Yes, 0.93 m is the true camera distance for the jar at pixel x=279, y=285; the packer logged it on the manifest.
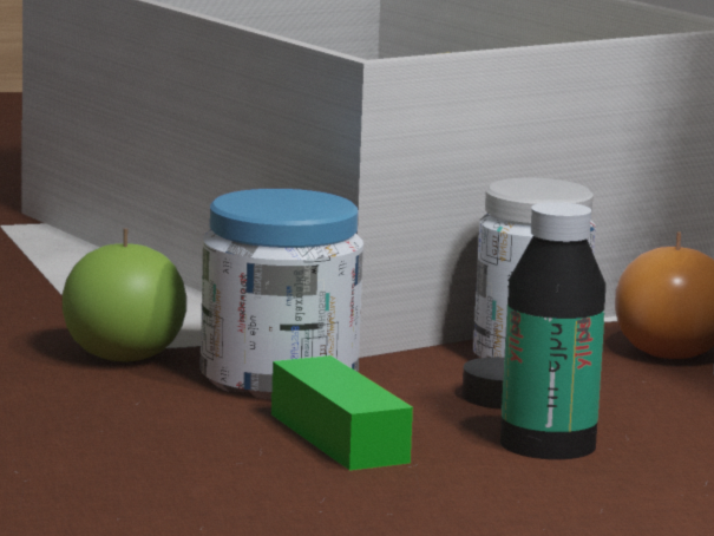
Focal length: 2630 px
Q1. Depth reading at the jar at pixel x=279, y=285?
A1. 0.93 m.

